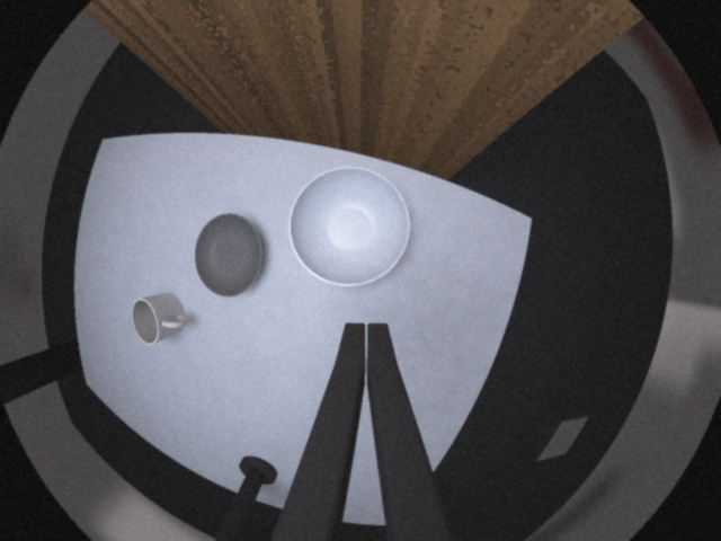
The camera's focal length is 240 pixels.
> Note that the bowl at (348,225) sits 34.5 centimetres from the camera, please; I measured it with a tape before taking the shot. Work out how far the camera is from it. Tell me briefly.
Based on your figure, 34.5 centimetres.
